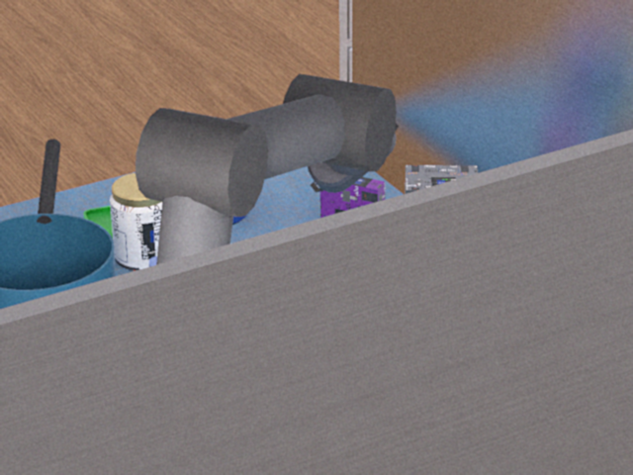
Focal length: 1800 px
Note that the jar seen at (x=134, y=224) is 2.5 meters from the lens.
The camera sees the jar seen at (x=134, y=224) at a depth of 2.5 meters.
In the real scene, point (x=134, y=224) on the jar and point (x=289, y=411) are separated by 1 meter, point to point.
